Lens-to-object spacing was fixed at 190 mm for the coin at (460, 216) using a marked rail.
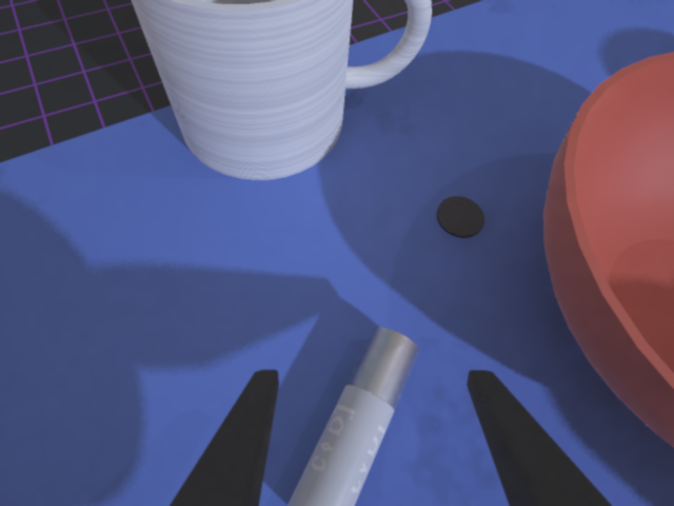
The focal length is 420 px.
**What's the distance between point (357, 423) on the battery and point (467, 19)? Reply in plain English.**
Straight line: 251 mm.

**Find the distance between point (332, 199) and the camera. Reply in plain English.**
Depth: 193 mm.

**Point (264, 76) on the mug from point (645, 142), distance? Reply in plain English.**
Straight line: 164 mm.

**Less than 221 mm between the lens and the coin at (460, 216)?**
yes

